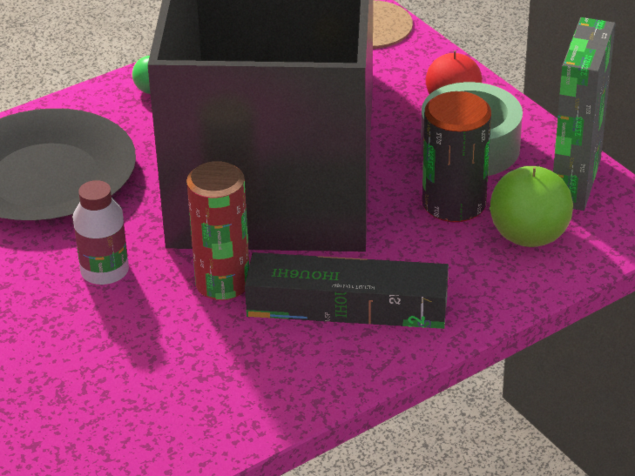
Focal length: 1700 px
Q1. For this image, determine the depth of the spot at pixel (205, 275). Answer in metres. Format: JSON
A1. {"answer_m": 1.62}

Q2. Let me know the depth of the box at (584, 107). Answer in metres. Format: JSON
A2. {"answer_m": 1.66}

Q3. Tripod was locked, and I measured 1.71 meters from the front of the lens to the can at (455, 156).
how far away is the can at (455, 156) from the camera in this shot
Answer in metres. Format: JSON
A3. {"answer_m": 1.71}

